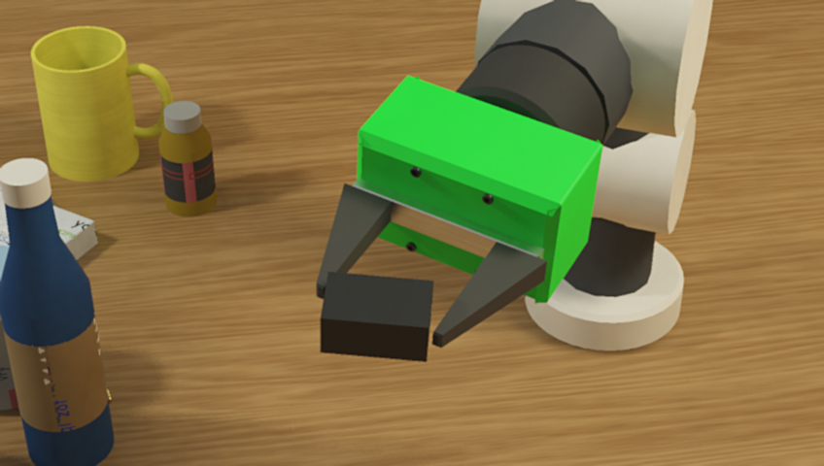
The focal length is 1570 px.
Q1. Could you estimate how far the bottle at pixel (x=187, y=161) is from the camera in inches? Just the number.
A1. 51

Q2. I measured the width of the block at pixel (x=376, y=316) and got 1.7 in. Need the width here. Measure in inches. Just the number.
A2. 1.7

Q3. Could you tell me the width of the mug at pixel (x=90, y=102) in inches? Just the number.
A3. 4.4

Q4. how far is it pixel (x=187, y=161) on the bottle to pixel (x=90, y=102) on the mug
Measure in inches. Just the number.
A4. 4.2

